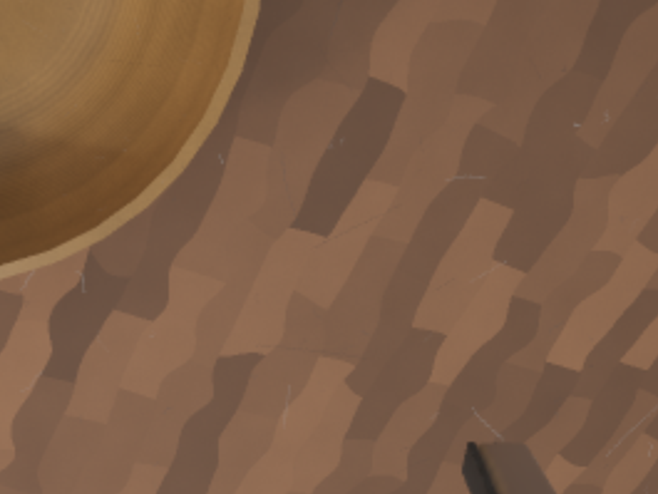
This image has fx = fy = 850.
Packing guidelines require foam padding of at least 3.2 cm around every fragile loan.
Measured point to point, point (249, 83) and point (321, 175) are 3 cm apart.
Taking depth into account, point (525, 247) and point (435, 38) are 6.6 cm apart.
